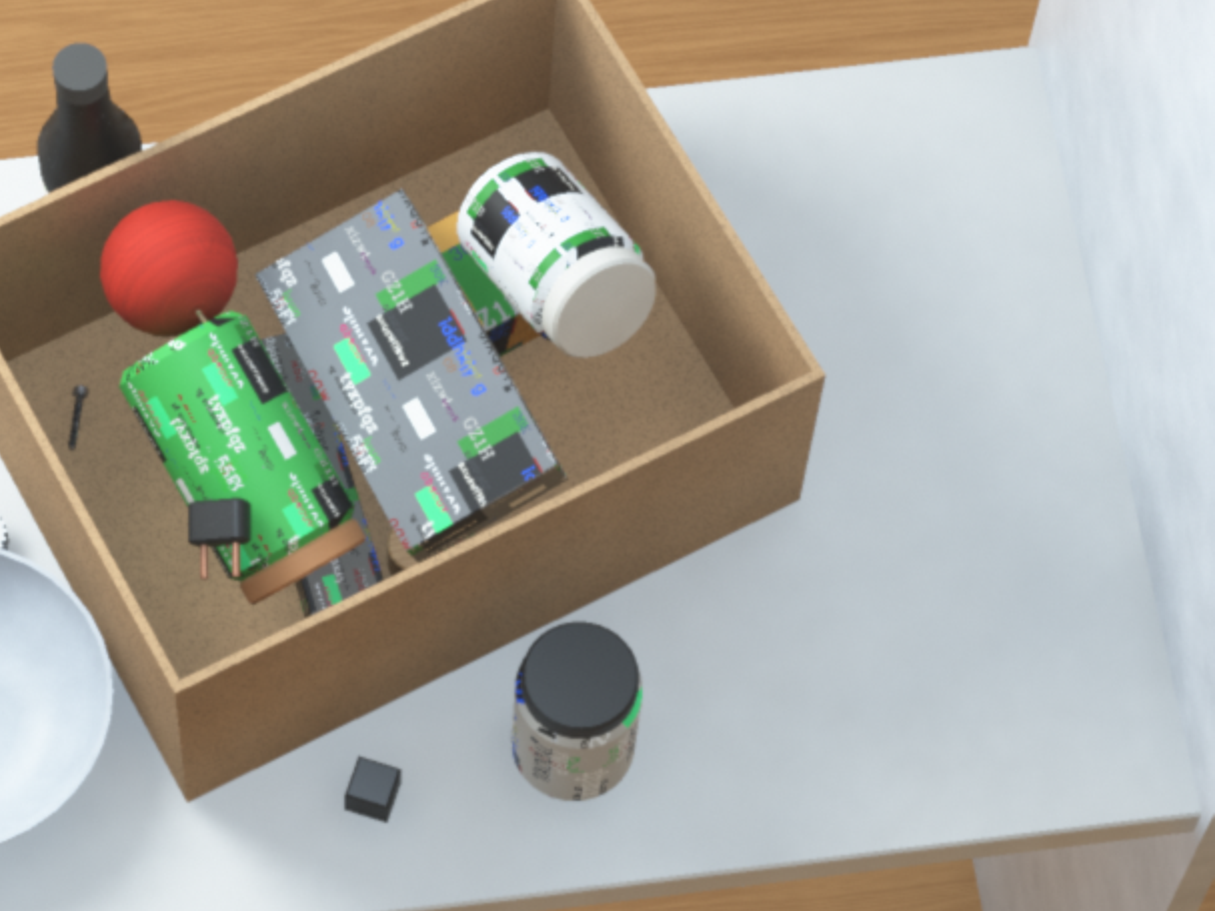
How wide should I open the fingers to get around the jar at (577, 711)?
0.07 m
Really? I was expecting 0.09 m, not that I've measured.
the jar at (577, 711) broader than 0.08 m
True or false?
false
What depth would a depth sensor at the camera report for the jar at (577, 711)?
2.47 m
